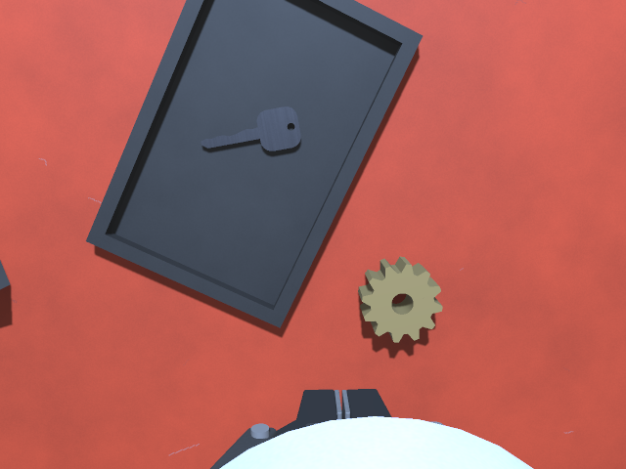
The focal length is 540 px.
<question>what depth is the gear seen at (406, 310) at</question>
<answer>about 11.4 inches</answer>
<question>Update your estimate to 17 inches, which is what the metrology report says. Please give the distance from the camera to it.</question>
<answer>17 inches</answer>
